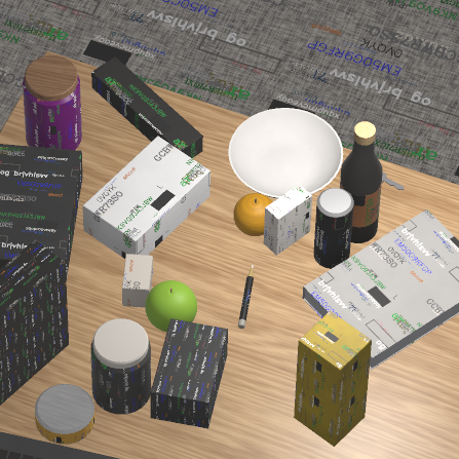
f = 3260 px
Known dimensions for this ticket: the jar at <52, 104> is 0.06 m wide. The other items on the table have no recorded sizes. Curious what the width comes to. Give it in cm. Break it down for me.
Physical size ≈ 6.0 cm (from the question)
There's nothing to calculate: the width is 6.0 cm.
